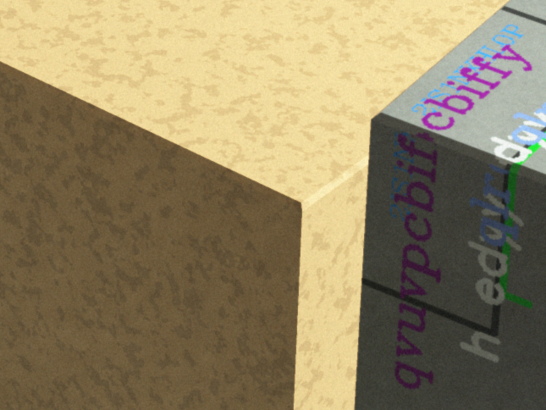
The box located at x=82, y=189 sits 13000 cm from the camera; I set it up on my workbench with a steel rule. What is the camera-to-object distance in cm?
About 50.6 cm, going by the photo. Is 13000 cm a typo?
